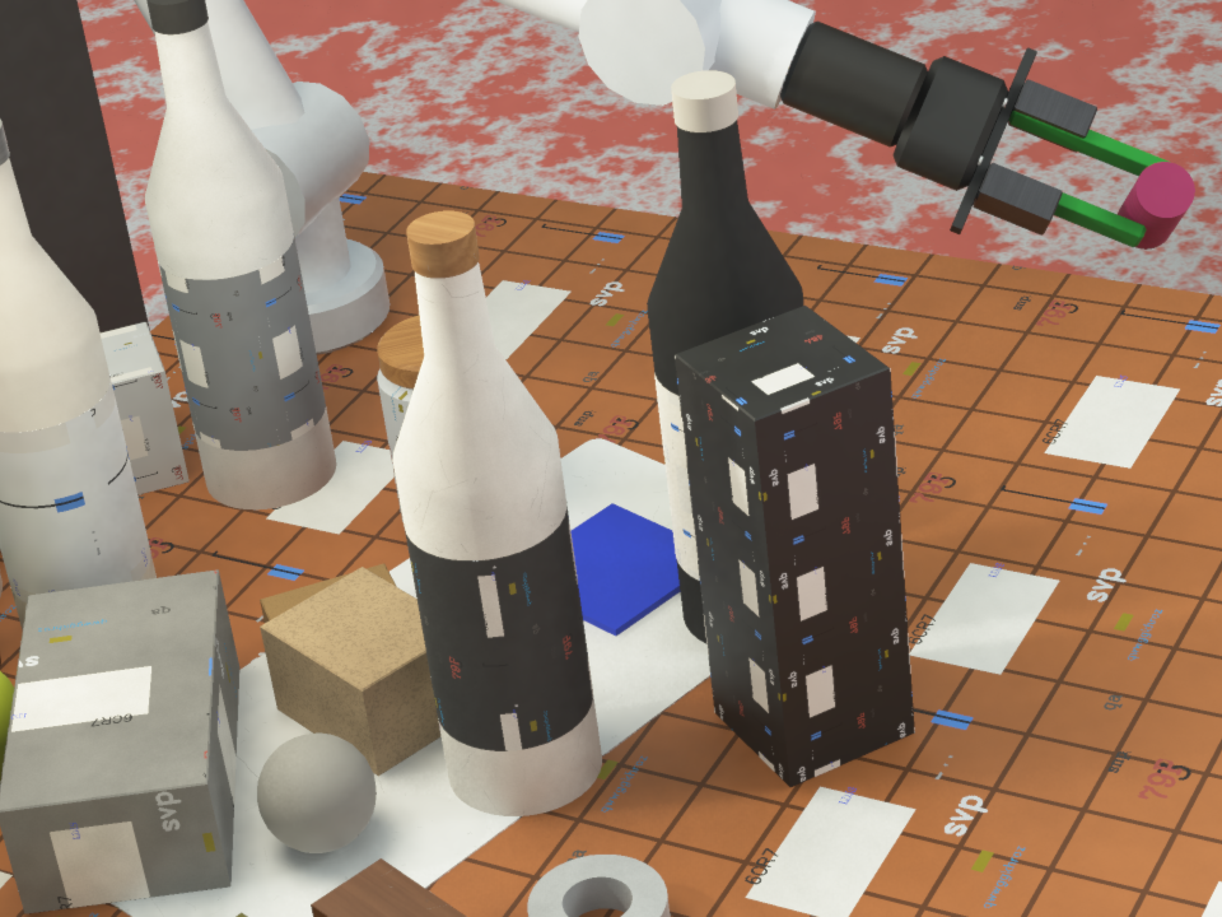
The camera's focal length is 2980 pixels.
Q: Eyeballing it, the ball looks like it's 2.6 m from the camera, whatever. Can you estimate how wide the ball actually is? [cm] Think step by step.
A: Distance from the camera ≈ 140.3 cm
Edge pixels: (274, 835), (358, 751)
Size in the image = sqrt((358 - 274)^2 + (835 - 751)^2) = 119 px
True size = distance from the camera * size in the image / focal length = 140.3 * 119 / 2980 = 5.6 cm
